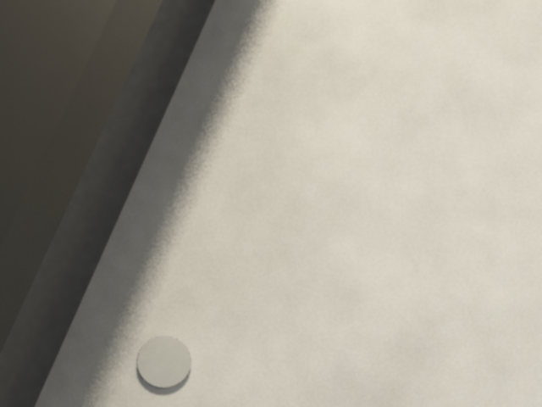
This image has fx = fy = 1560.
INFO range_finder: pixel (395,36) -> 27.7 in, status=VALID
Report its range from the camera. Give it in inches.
27.7
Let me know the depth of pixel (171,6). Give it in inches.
24.5
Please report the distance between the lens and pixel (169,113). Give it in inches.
27
